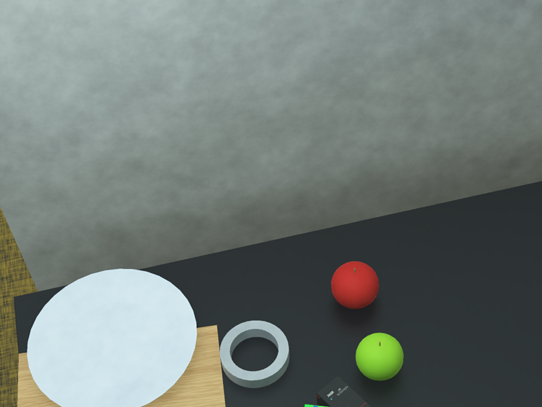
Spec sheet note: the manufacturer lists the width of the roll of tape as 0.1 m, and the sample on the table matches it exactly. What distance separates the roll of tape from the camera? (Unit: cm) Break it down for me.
Actual size ≈ 10.0 cm (your figure)
Edges: (220, 354), (289, 354)
Size in pixels = 289 - 220 = 69 px
Focal length ≈ 1050 px
Depth = focal length * actual size / size in pixels = 1050 * 10.0 / 69 = 152.2 cm
